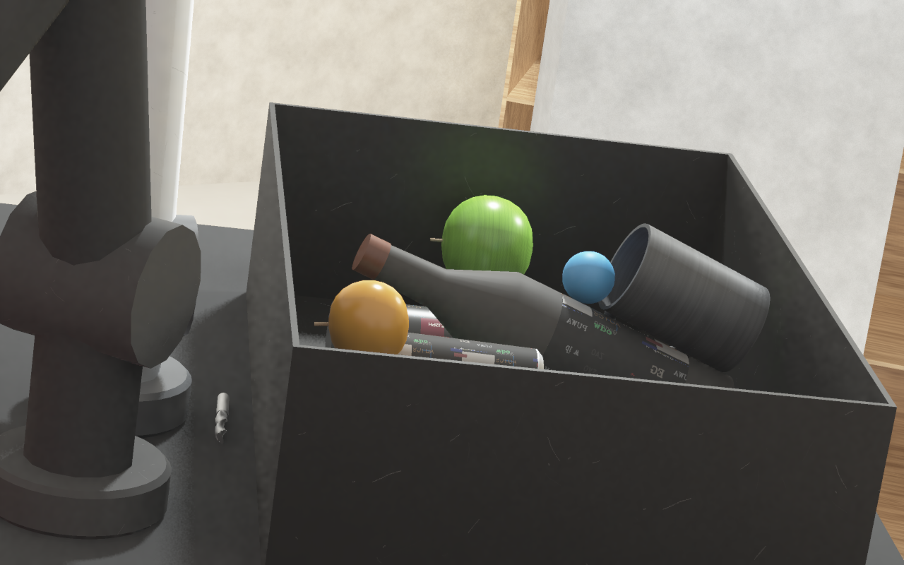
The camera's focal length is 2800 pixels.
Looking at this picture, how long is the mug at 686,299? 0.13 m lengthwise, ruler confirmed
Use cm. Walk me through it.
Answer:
Actual span = 13.0 cm, as given
So the length is 13.0 cm.
